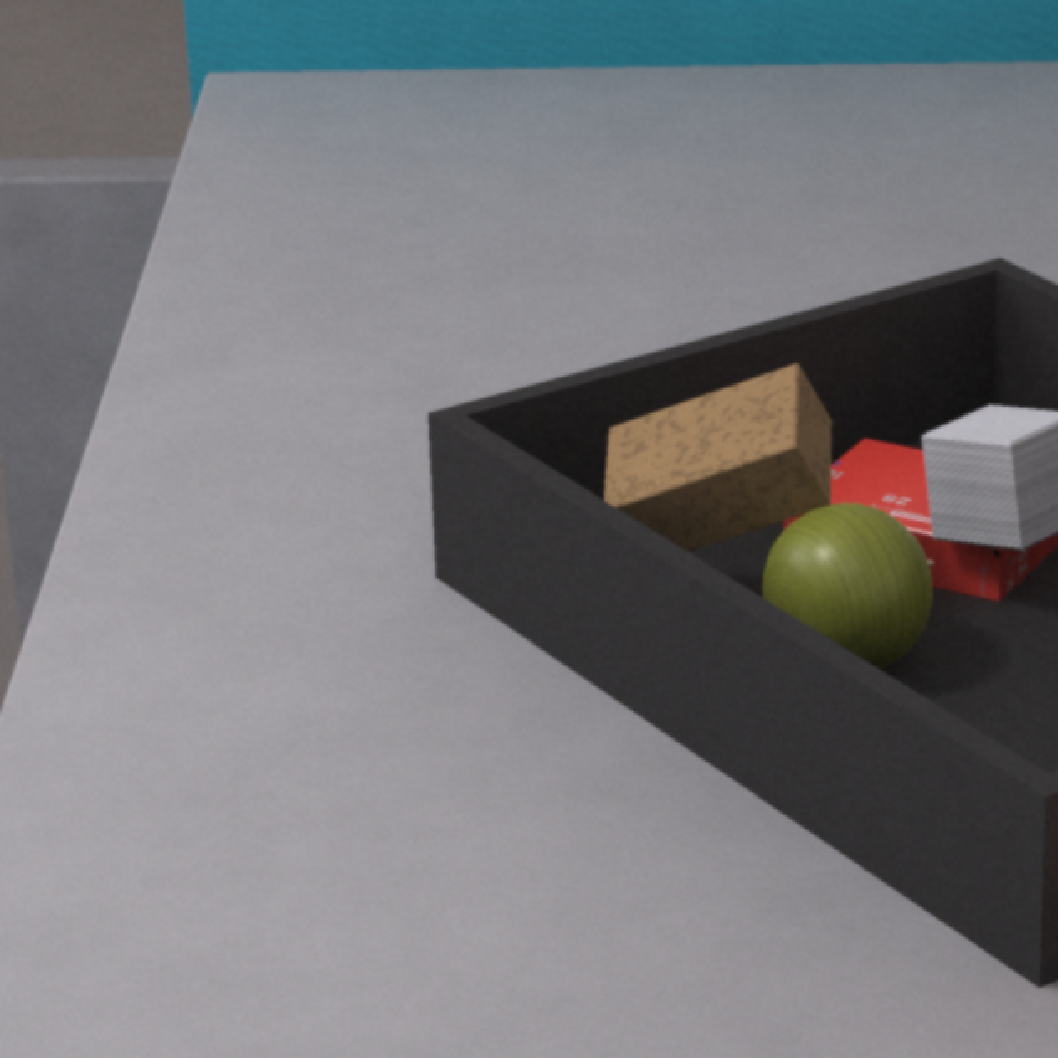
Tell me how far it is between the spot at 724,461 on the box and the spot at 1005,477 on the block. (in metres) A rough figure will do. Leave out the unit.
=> 0.1
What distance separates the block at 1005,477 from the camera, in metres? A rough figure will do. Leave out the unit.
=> 1.5
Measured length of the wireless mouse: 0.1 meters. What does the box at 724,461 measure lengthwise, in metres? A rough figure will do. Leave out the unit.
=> 0.1
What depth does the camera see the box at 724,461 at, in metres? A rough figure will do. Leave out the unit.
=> 1.5
